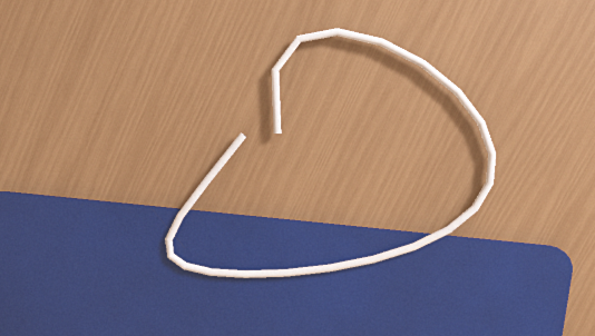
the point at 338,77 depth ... 32 cm.
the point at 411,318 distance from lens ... 33 cm.
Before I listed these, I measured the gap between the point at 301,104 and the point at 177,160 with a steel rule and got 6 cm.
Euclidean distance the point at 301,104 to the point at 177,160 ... 6 cm.
